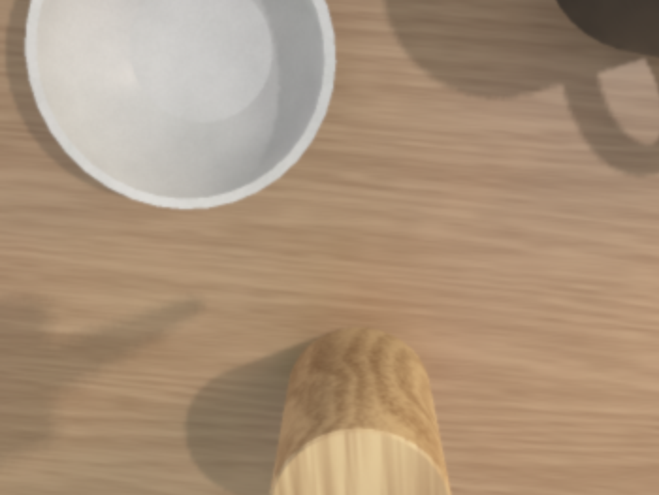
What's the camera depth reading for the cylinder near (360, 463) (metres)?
about 0.222 meters

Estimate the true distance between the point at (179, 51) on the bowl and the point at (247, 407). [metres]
about 0.127 meters

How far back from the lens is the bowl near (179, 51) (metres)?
about 0.254 meters

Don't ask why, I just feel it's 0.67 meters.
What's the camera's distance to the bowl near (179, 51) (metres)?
about 0.254 meters

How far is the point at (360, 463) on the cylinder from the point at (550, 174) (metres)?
about 0.113 meters

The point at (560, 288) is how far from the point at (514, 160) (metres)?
about 0.048 meters

